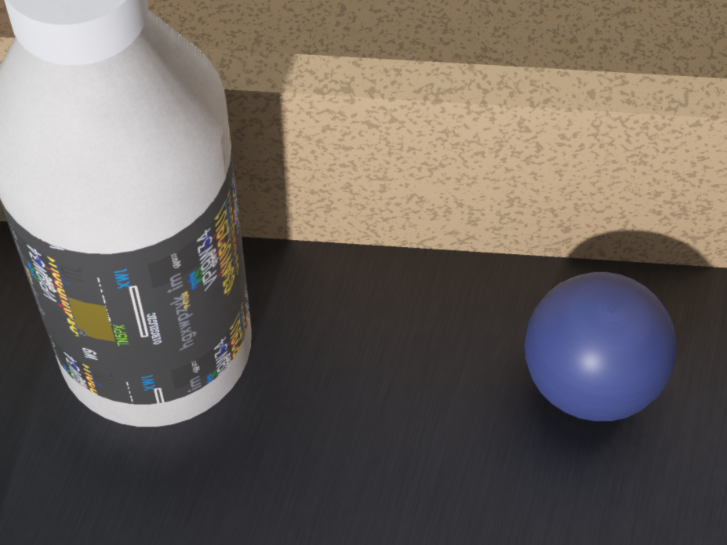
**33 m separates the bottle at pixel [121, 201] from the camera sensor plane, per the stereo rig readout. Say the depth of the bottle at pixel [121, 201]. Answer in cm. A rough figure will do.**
33 m can't be right. It looks like about 33 cm.

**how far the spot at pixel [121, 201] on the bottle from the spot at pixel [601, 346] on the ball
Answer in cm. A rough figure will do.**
14 cm

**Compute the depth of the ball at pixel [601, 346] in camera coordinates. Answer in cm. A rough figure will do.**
40 cm

